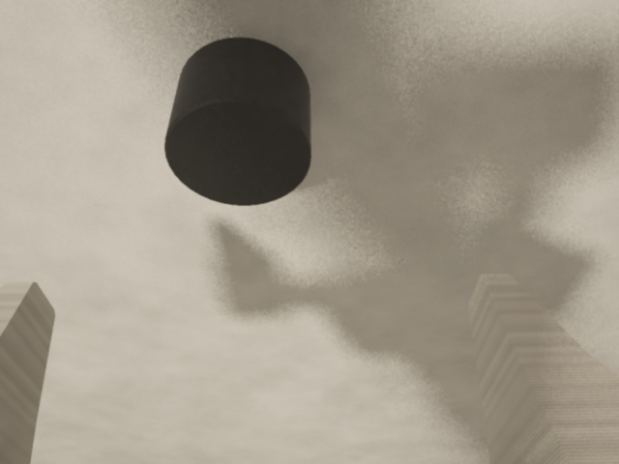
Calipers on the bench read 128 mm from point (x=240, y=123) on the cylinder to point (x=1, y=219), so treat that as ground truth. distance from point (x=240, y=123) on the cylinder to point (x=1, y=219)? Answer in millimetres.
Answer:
128 mm
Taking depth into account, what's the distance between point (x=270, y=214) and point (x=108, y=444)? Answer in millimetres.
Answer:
294 mm
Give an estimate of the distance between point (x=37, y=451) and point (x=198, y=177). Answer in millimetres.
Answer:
374 mm
